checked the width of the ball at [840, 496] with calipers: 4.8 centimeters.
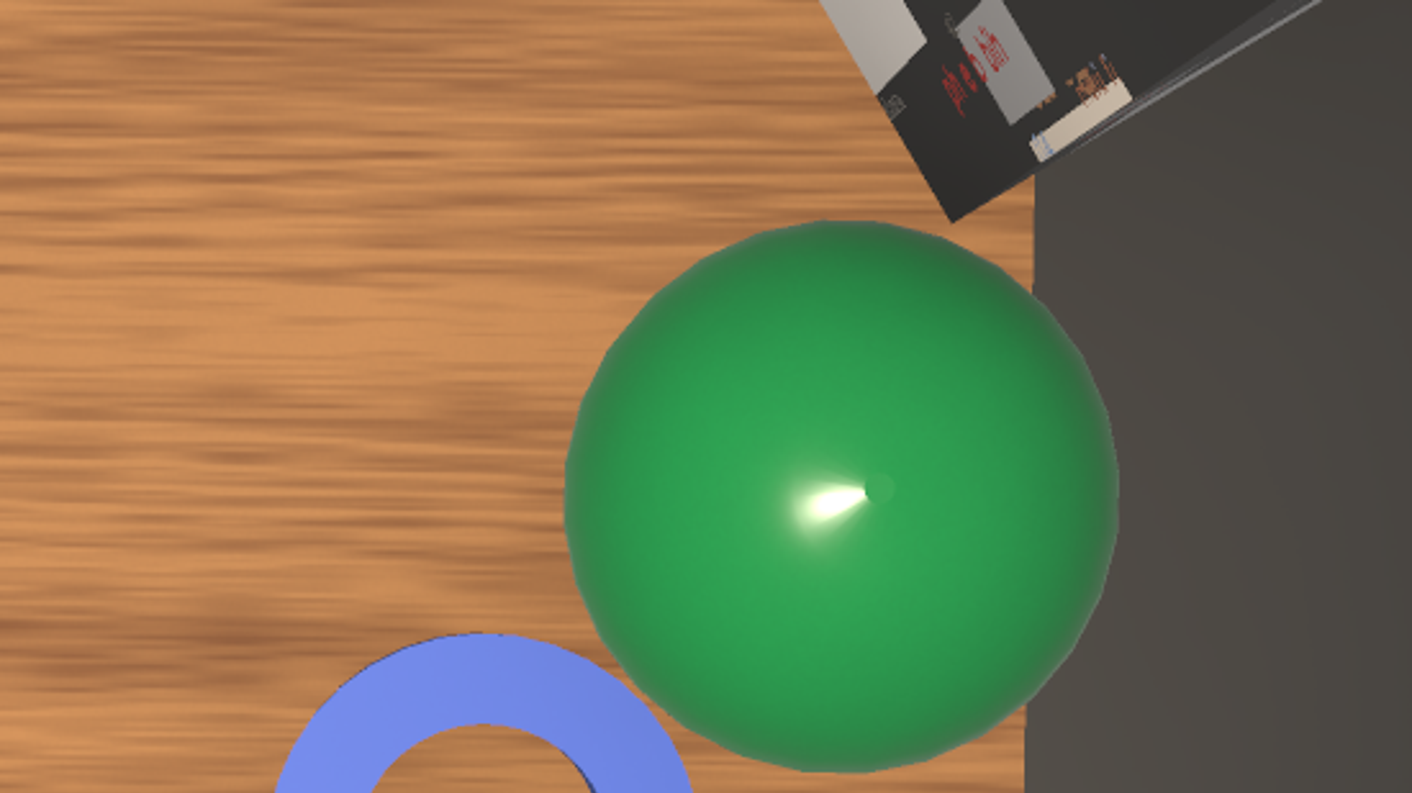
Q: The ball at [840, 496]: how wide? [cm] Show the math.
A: Real span ≈ 4.8 cm, as given
No estimate is needed, so the answer is 4.8 cm.
